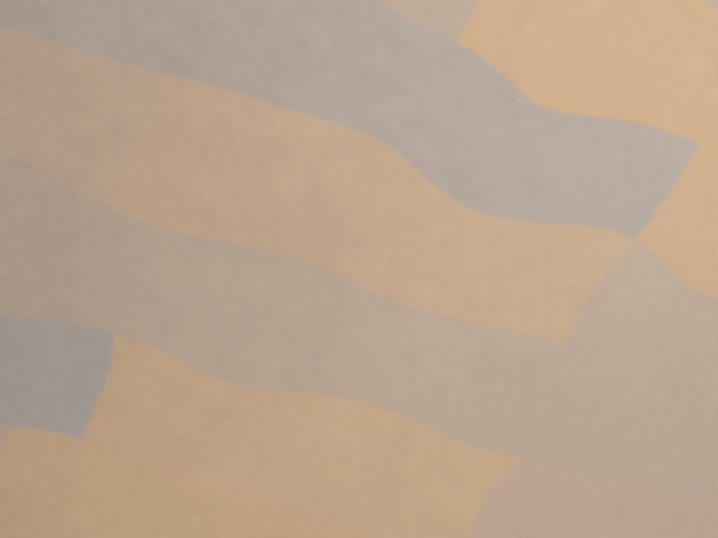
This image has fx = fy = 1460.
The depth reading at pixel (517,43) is 40.9 centimeters.
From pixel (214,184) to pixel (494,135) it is 8.3 centimeters.
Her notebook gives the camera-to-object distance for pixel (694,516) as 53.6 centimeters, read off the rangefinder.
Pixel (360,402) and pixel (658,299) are 10.3 centimeters apart.
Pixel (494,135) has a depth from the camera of 42.7 centimeters.
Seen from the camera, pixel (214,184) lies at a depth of 42.8 centimeters.
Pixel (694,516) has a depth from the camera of 53.6 centimeters.
